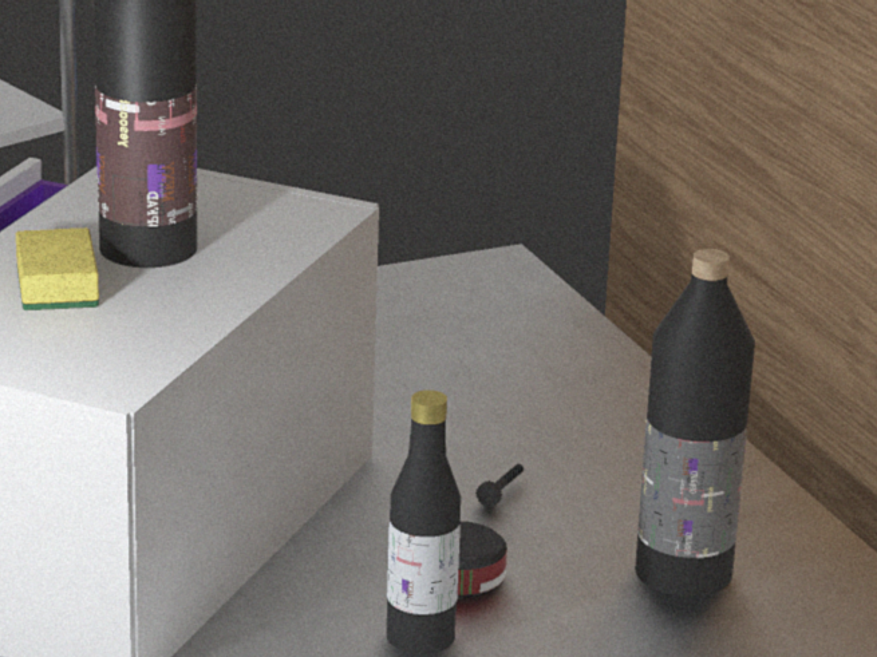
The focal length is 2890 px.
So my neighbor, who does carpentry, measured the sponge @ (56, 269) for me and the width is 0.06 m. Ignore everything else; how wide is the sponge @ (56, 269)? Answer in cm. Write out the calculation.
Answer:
Physical size = 6.0 cm (given)
Answer: 6.0 cm
